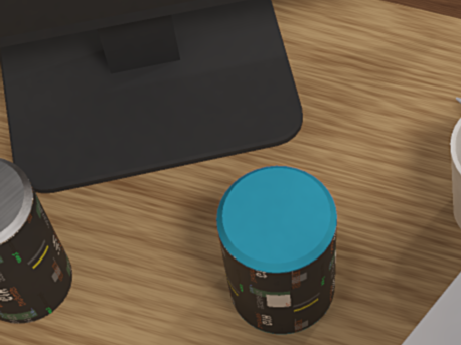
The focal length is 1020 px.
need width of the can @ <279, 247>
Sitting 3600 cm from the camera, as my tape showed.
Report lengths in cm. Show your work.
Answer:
3600 cm can't be right, so I'll go by the picture.
Depth ≈ 62.7 cm
Opposite edges: (221, 250), (335, 250)
Apparent span = 335 − 221 = 114 px
Real span = depth × apparent span / focal length = 62.7 × 114 / 1020 = 7.0 cm
